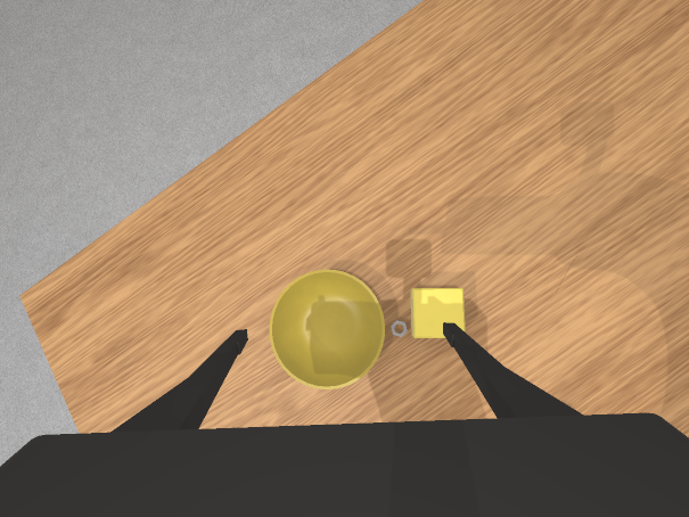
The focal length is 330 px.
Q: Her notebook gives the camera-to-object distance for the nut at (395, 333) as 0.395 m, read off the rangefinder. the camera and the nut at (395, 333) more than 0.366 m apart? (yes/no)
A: Yes
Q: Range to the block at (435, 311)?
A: 0.351 m
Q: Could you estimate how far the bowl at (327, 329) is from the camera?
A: 0.412 m
